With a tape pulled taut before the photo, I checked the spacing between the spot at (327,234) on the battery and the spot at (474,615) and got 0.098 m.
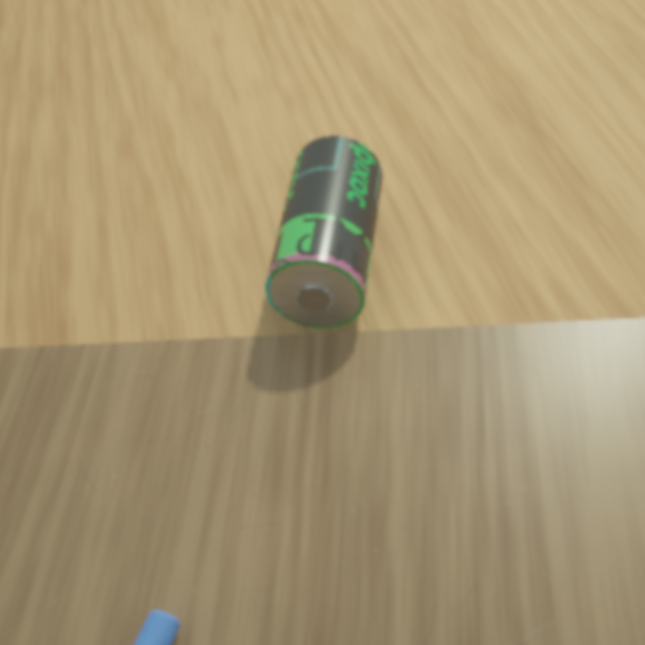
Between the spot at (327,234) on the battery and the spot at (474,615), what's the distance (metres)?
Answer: 0.098 m
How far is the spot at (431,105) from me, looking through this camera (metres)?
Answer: 0.261 m
